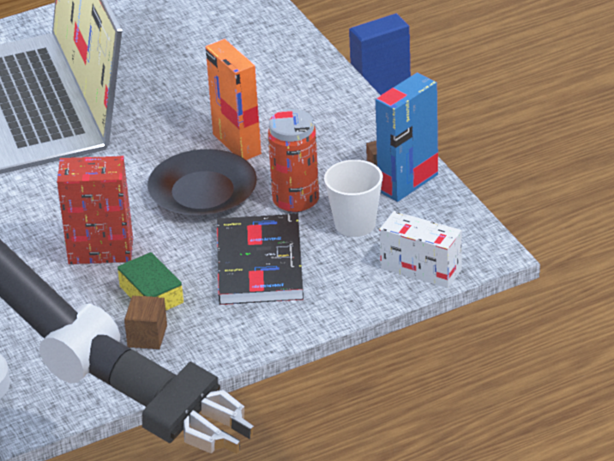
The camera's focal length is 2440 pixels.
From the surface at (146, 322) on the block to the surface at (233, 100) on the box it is 47 cm.
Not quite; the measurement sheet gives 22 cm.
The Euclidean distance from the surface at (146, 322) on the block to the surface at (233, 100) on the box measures 22 cm.
